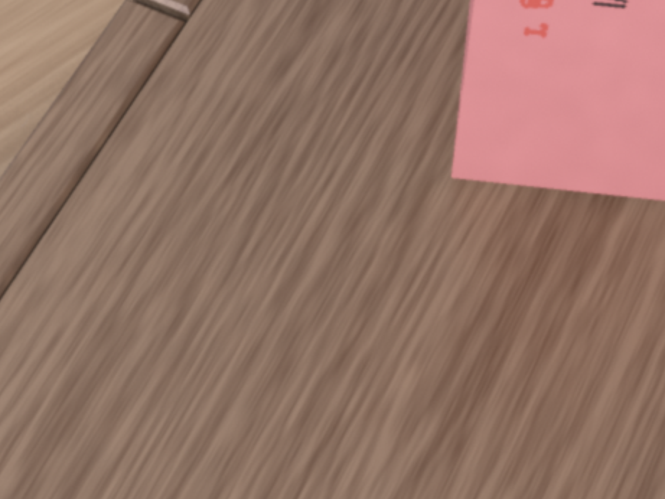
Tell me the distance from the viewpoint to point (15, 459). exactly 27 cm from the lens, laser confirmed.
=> According to the information above, 27 cm.
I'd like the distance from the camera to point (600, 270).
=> 28.9 cm.
